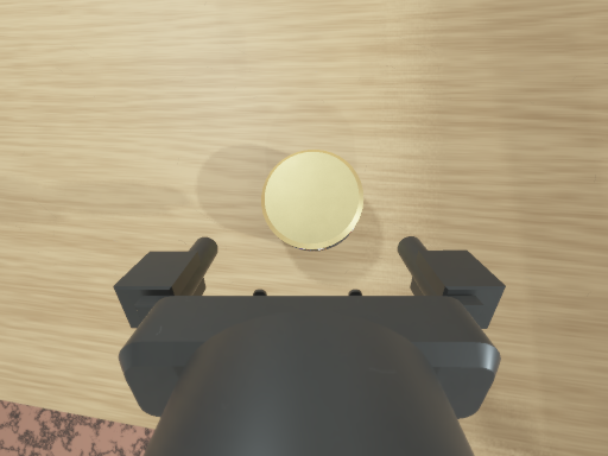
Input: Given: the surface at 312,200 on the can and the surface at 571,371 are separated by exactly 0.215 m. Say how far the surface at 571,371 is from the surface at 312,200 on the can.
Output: 0.215 m
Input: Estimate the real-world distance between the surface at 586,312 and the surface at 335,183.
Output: 0.2 m
